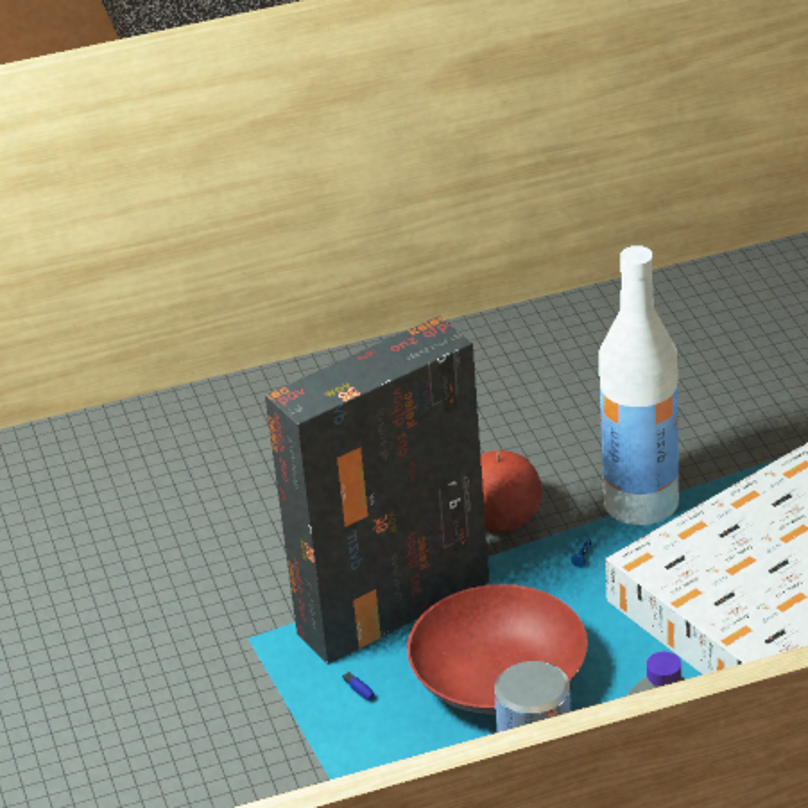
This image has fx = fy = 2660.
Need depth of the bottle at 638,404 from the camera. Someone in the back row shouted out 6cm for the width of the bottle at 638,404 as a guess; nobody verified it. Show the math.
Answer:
True span ≈ 7.3 cm
Opposite edges: (601, 386), (676, 384)
Span in the image = √((676 - 601)² + (386 - 384)²) = 75 px
Depth = focal length × true span / span in the image = 2660 × 7.3 / 75 = 258.9 cm
